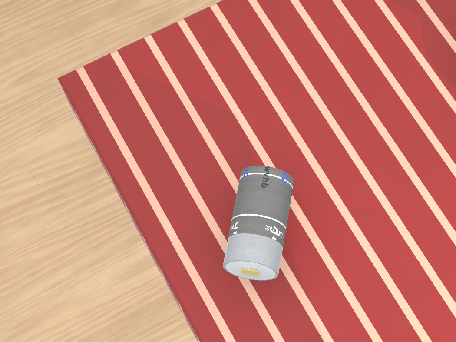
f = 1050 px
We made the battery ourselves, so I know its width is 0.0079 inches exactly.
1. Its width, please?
About 1.3 inches, going by the photo. Is 0.0079 inches a typo?
